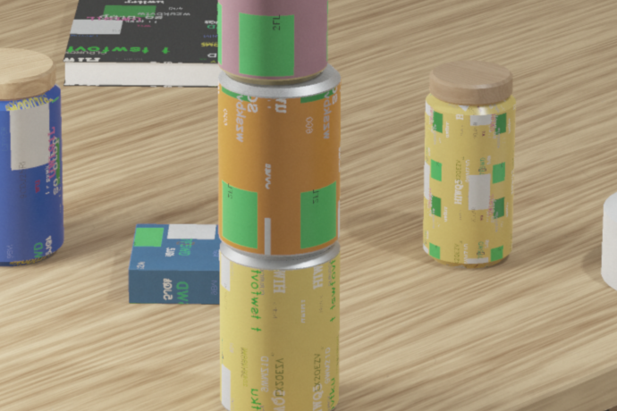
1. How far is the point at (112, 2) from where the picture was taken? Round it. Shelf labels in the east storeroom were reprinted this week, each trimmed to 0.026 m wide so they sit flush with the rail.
The depth of the point at (112, 2) is 3 m.
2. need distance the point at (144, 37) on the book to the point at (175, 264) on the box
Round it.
Straight-line distance, the point at (144, 37) on the book to the point at (175, 264) on the box: 0.5 m.
